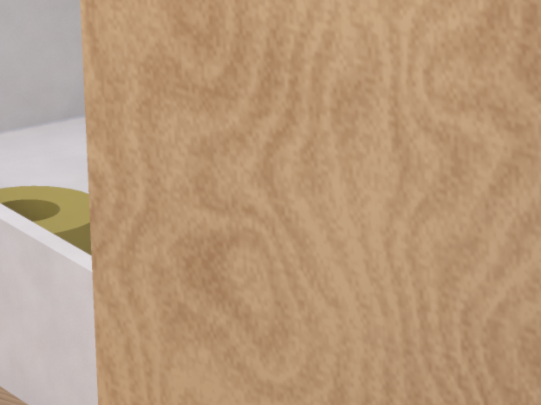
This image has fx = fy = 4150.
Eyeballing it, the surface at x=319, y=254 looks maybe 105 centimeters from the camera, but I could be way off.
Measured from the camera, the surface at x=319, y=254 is 141 centimeters away.
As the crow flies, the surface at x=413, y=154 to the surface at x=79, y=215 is 49 centimeters.
